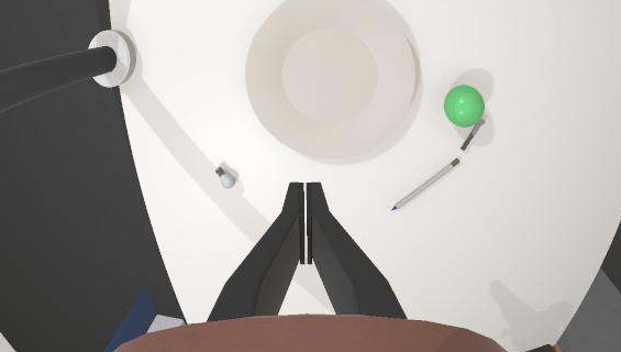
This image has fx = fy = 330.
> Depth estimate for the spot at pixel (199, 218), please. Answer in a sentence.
Along the camera's viewing axis, the spot at pixel (199, 218) is 0.539 m out.
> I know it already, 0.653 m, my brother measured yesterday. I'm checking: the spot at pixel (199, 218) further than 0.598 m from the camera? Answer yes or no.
yes
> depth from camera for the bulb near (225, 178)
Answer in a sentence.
Relative to the camera, the bulb near (225, 178) sits at a depth of 0.581 m.
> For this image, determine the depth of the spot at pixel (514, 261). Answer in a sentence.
The range from the camera to the spot at pixel (514, 261) is 0.646 m.
